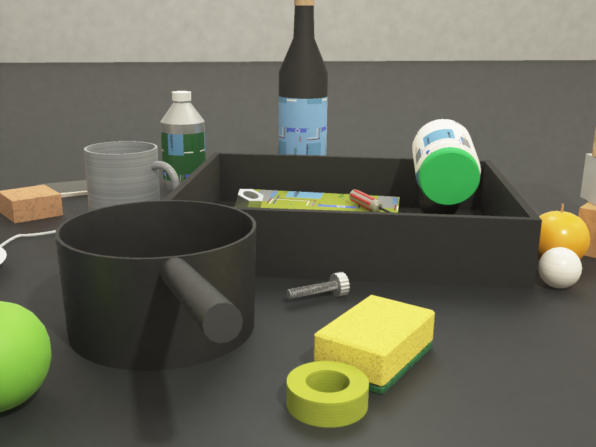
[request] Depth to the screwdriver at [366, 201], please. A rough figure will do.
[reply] 89 cm
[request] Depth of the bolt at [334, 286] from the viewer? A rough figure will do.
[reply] 68 cm
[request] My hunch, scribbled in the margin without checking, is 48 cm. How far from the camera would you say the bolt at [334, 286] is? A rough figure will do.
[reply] 68 cm
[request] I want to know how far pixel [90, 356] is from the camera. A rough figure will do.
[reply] 56 cm
